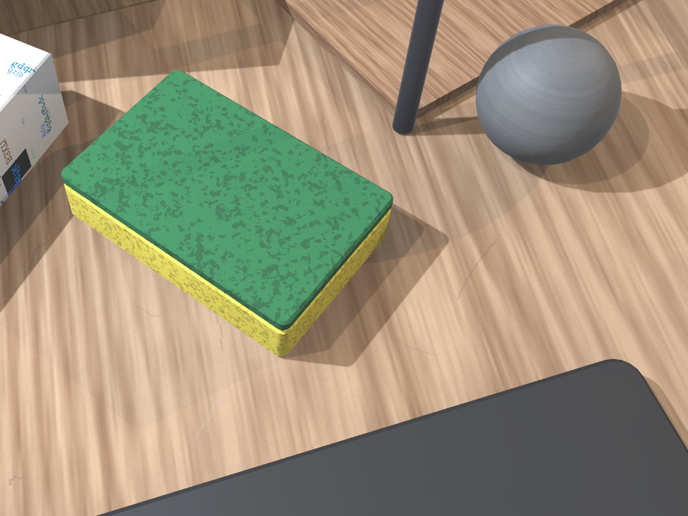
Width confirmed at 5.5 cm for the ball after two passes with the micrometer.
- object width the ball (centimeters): 5.5
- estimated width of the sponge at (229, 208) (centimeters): 7.6
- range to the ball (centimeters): 34.6
